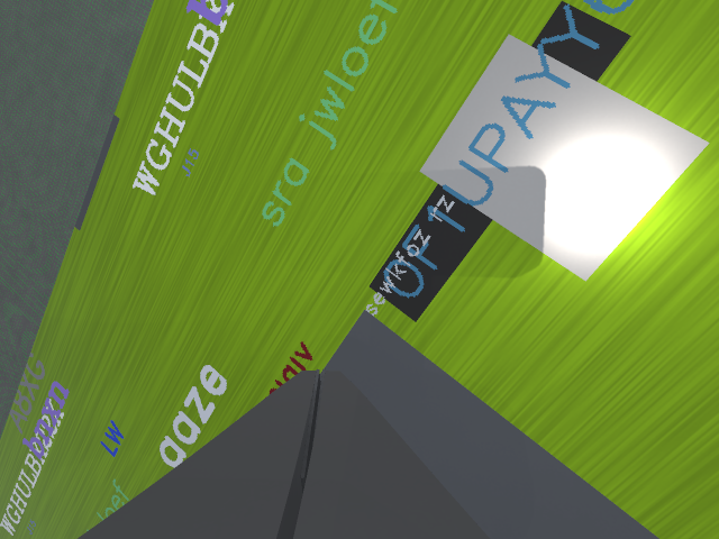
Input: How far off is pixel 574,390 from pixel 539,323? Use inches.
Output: about 0.8 in
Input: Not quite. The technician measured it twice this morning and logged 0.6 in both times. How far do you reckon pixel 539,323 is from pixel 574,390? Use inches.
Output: 0.6 in
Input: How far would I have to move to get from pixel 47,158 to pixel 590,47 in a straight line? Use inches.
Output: about 59.3 in
